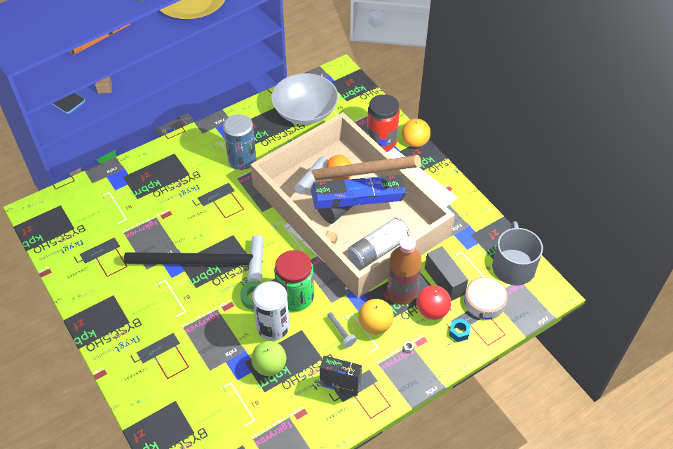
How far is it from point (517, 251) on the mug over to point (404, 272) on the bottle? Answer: 0.31 metres.
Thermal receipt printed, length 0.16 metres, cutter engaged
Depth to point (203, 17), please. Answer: 2.61 metres.
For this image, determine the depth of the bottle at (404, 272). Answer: 1.66 metres.
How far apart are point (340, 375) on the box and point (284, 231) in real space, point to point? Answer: 0.41 metres.
